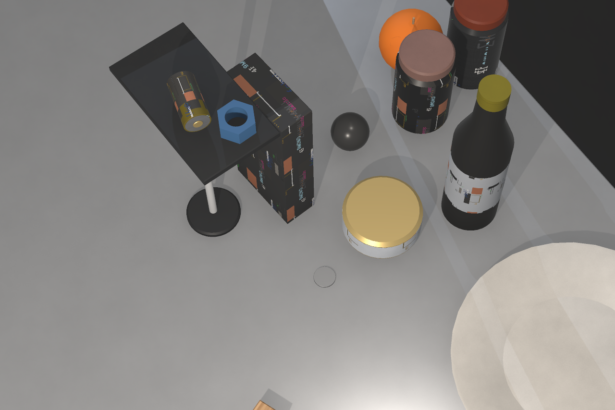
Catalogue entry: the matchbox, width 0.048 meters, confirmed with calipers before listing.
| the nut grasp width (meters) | 0.031 |
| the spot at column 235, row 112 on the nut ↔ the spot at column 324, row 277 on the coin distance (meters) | 0.255 |
